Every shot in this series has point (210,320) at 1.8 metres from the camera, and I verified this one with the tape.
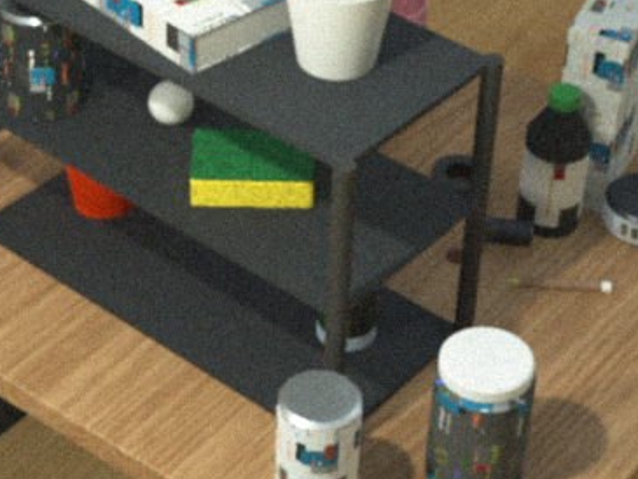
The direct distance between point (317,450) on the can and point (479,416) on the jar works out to 0.14 metres.
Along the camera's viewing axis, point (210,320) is 1.8 metres out.
